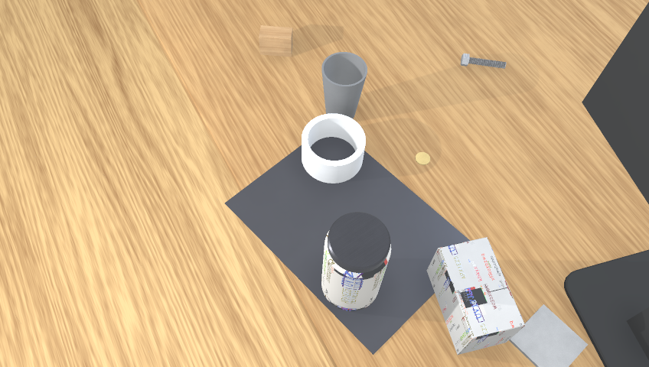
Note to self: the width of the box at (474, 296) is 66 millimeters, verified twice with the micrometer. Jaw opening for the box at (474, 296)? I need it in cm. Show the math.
Actual span ≈ 6.6 cm (from the question)
There's nothing to calculate: the width is 6.6 cm.
